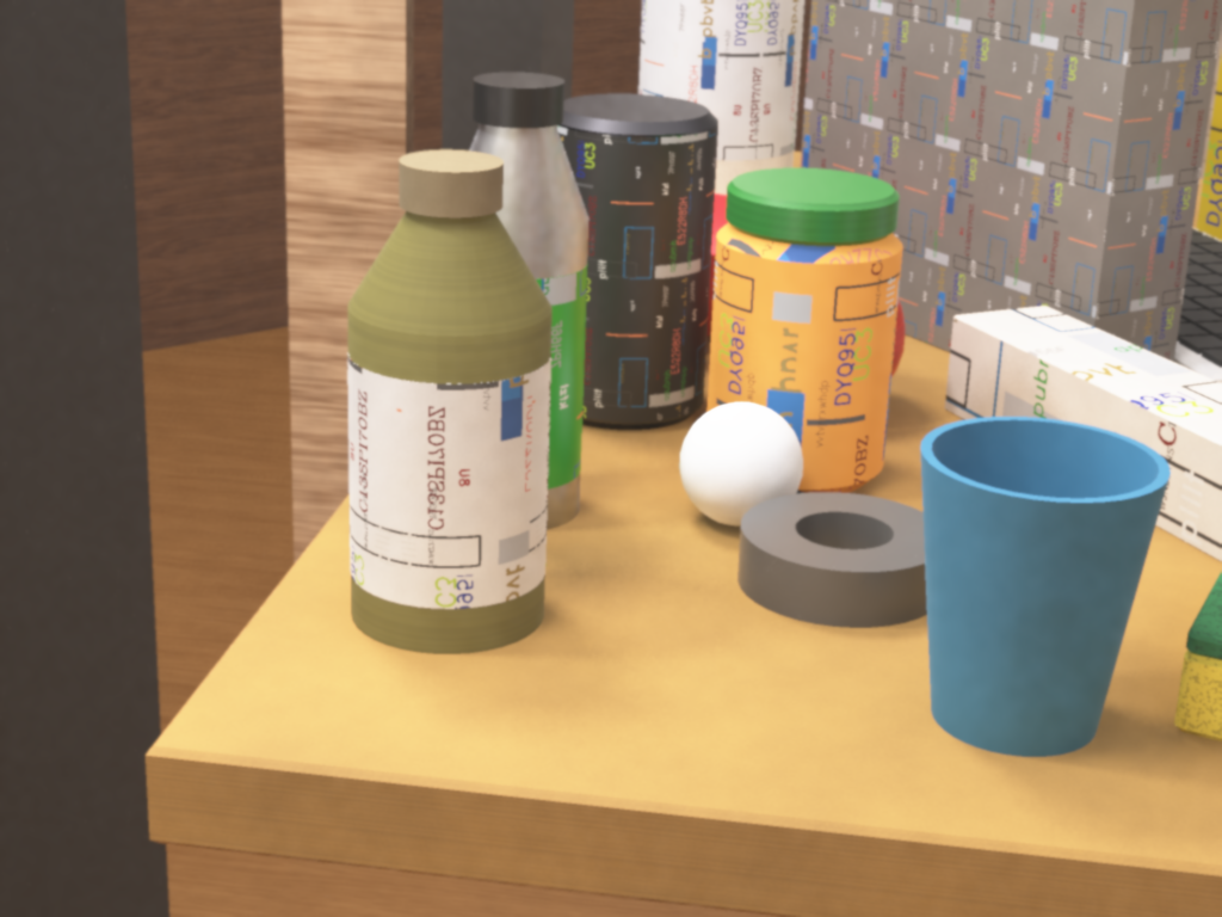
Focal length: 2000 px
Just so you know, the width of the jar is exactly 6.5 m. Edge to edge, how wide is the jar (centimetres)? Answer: That 6.5 m doesn't fit this picture. I'd estimate 6.5 centimeters.
